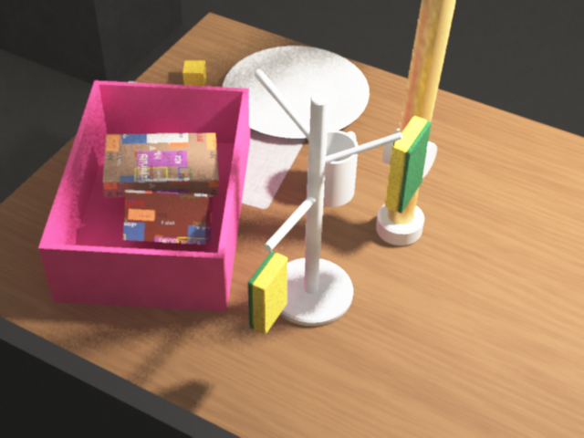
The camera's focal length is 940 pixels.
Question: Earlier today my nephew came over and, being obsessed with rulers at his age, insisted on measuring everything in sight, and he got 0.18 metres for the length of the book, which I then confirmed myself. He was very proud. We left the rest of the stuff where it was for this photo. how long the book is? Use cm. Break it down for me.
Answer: True span ≈ 18.0 cm (as stated)
No estimate is needed, so the answer is 18.0 cm.
